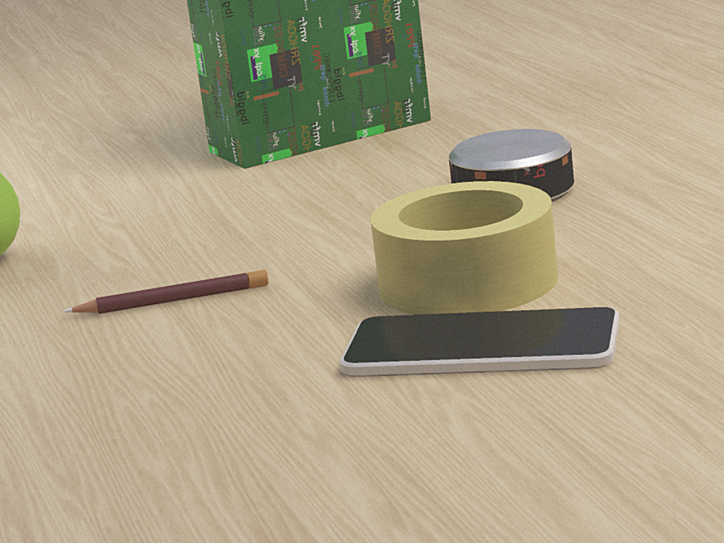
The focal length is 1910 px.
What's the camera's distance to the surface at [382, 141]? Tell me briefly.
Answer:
It's 149.6 cm away.
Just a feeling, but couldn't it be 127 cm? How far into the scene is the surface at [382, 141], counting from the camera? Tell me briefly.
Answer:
About 149.6 cm.
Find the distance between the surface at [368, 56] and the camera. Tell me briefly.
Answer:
Roughly 149.4 cm.
